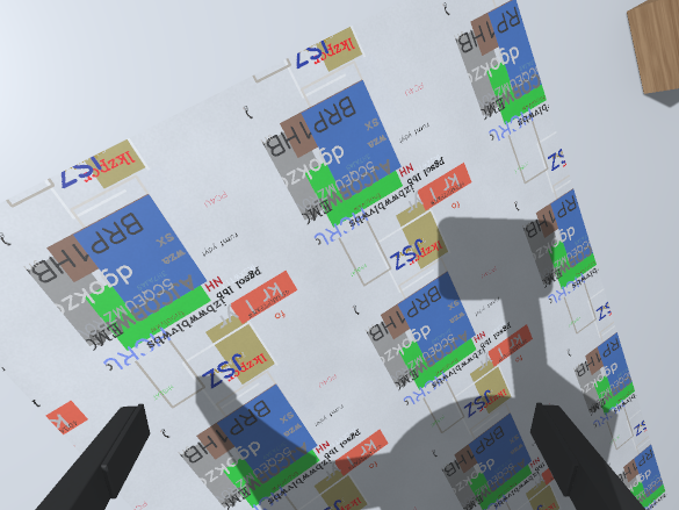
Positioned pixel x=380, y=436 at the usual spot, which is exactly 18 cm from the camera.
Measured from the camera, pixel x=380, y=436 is 18 cm away.
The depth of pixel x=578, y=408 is 21 cm.
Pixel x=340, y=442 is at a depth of 17 cm.
